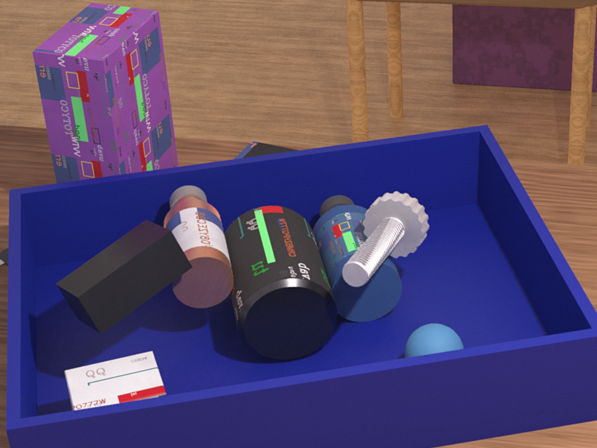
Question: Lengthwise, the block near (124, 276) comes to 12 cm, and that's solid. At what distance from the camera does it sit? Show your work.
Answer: True size: about 12.0 cm (given)
Opposite edges: (73, 312), (176, 239)
Size in pixels = sqrt((176 - 73)^2 + (312 - 239)^2) = 126 px
Focal length: about 1410 px
Depth = focal length * true size / size in pixels = 1410 * 12.0 / 126 = 134.3 cm
